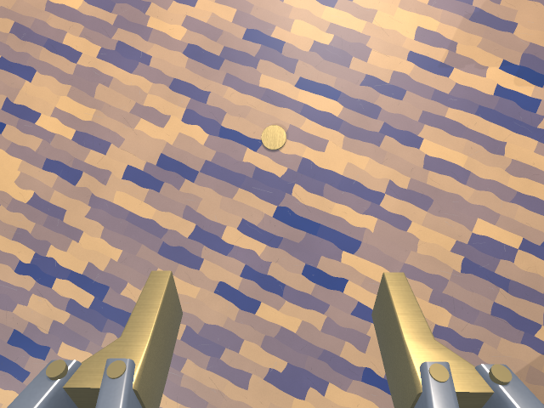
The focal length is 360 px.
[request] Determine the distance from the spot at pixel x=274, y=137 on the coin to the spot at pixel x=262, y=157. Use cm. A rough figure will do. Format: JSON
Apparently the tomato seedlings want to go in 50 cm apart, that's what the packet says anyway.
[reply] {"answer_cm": 2}
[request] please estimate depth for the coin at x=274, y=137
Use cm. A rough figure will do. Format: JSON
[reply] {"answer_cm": 29}
